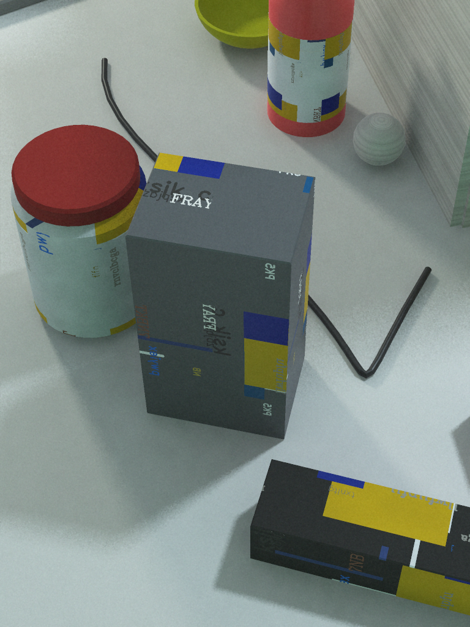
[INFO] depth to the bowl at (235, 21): 100 centimeters
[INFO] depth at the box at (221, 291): 63 centimeters
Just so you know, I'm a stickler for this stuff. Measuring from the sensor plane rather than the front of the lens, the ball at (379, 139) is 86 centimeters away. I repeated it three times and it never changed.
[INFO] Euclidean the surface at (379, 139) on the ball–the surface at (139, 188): 22 centimeters
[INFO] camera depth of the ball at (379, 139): 86 centimeters
